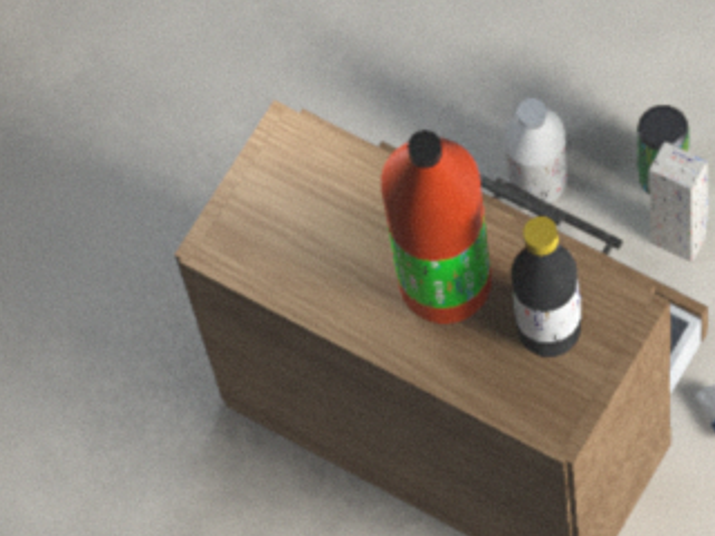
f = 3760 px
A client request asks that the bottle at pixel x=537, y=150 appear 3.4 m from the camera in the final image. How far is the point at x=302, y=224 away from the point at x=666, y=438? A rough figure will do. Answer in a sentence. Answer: The Euclidean distance from the point at x=302, y=224 to the point at x=666, y=438 measures 0.5 m.
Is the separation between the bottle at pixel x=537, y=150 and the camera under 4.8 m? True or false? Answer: true
